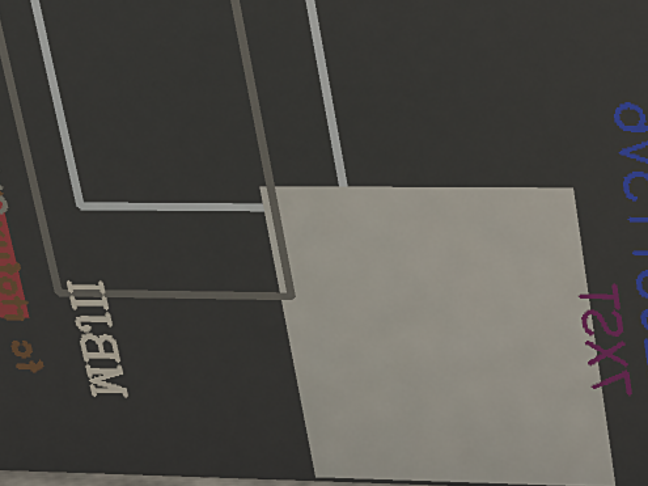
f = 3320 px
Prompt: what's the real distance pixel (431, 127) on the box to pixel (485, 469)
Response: Roughly 0.053 meters

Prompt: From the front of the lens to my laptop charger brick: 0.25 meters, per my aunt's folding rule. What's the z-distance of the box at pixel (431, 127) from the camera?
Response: Roughly 0.424 meters

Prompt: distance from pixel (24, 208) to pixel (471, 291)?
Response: Roughly 0.063 meters

